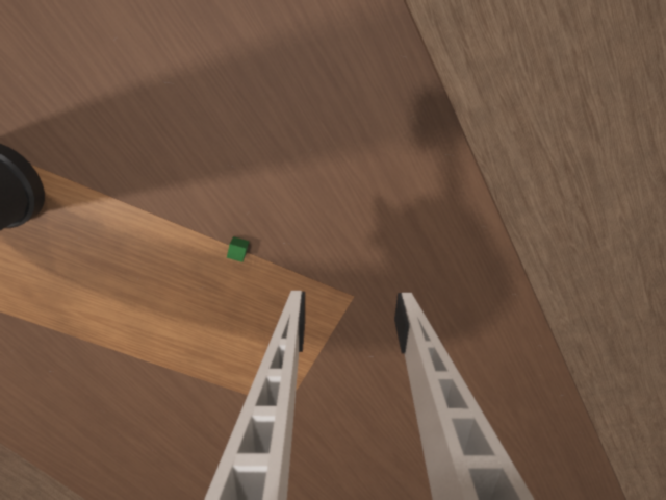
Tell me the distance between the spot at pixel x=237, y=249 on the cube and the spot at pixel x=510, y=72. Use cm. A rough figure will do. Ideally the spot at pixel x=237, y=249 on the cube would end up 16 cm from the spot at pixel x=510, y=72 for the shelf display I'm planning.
107 cm
